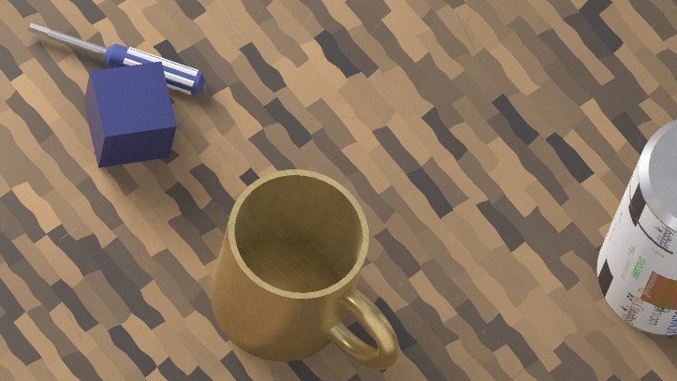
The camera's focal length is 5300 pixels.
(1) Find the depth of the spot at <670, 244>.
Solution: approximately 251cm
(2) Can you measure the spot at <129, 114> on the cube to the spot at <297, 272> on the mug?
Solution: approximately 11cm
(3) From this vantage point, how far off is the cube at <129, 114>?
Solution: approximately 258cm
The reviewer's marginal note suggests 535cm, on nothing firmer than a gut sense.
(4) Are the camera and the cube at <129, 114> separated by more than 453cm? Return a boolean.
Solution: false
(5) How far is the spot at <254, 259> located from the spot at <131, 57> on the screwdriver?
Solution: approximately 12cm
